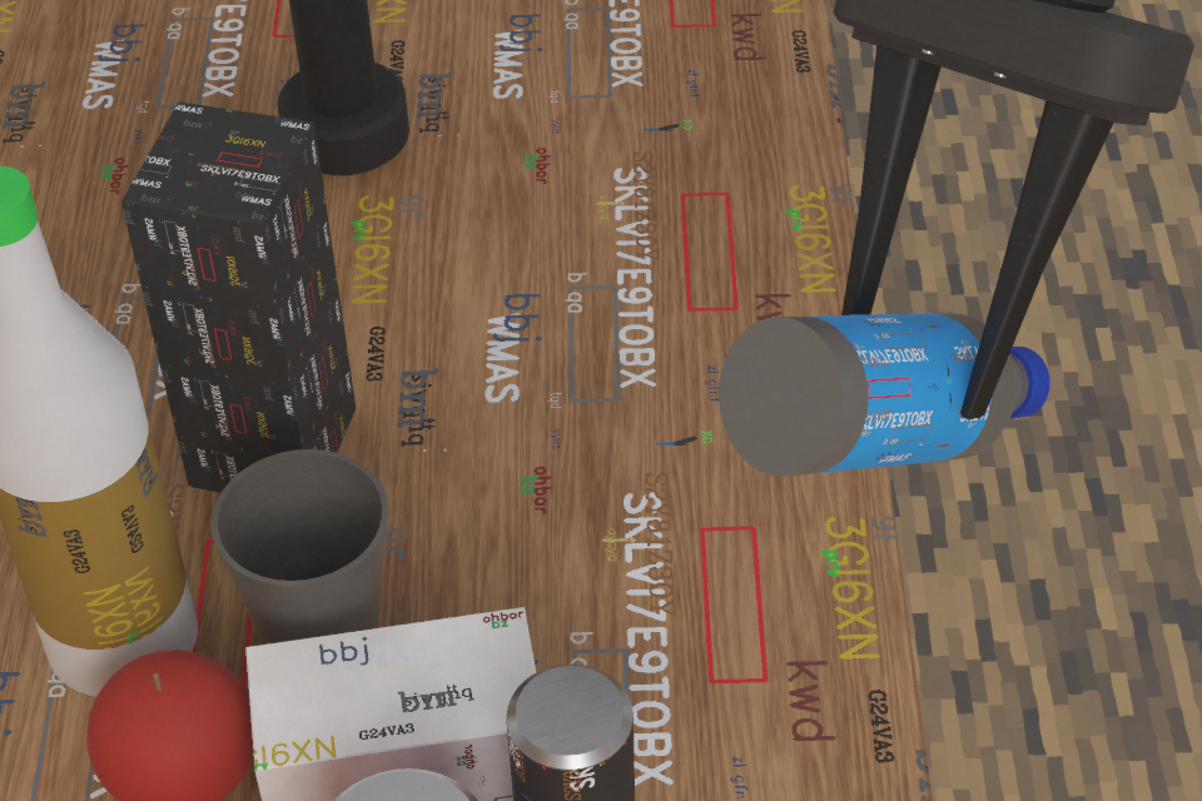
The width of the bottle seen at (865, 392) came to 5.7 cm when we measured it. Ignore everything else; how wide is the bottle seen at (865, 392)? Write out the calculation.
Actual size ≈ 5.7 cm (your figure)
No estimate is needed, so the answer is 5.7 cm.
